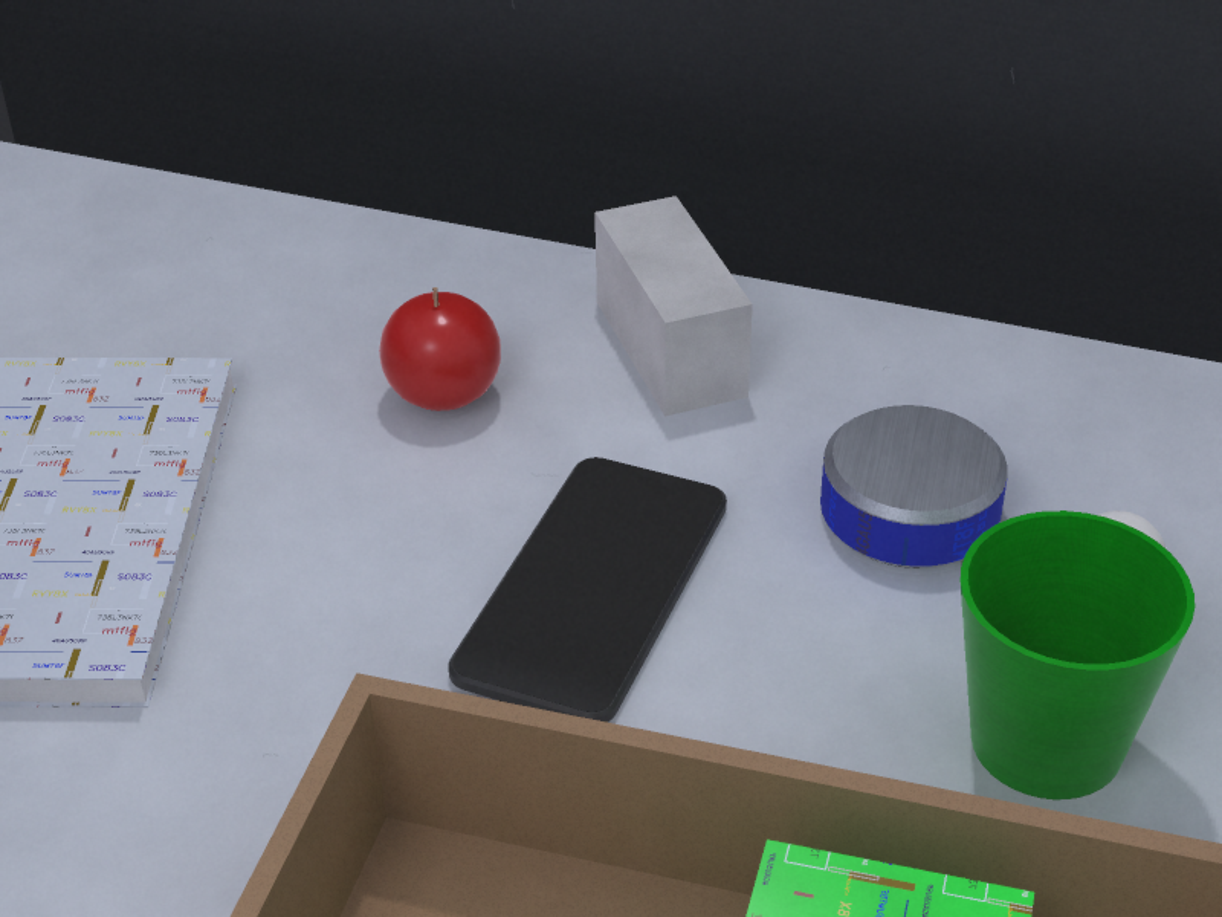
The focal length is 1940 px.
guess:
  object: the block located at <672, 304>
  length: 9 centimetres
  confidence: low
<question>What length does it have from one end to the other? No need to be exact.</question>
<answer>12 centimetres</answer>
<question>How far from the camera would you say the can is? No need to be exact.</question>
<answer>89 centimetres</answer>
